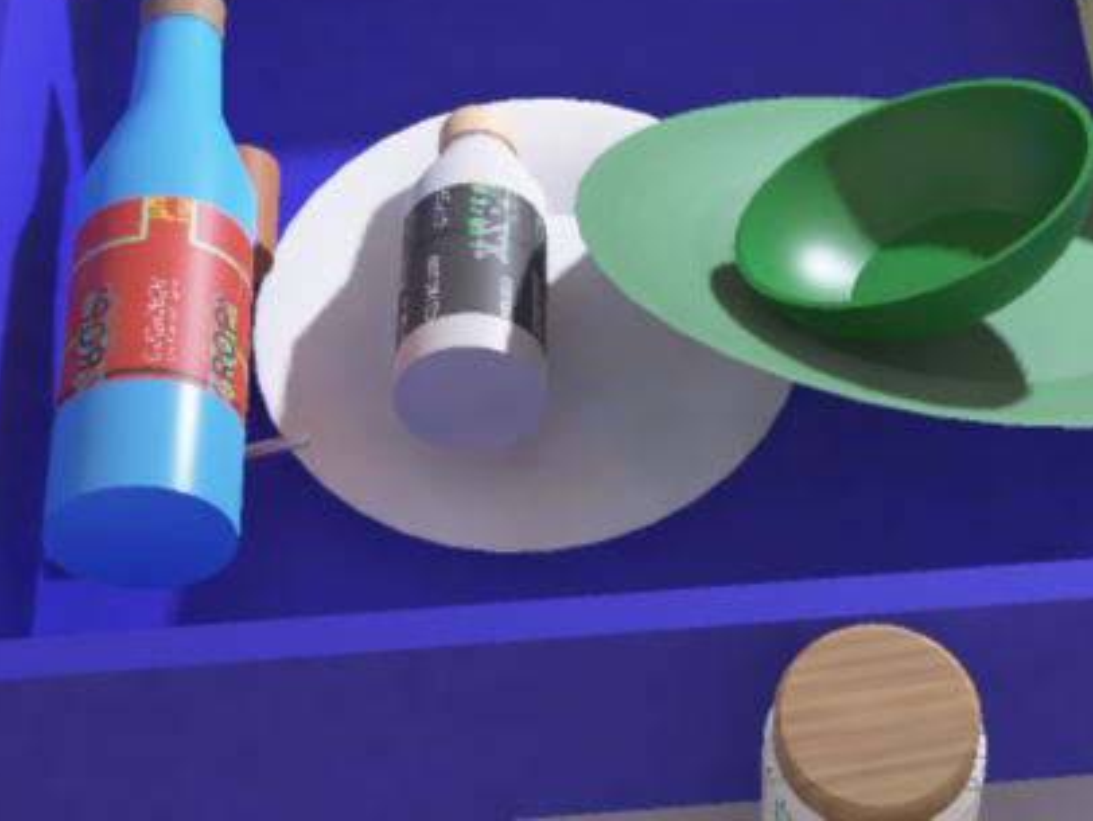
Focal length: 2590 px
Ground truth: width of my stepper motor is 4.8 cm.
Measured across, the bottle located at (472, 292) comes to 4.9 cm.
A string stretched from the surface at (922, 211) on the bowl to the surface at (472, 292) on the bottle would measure 15.7 cm.
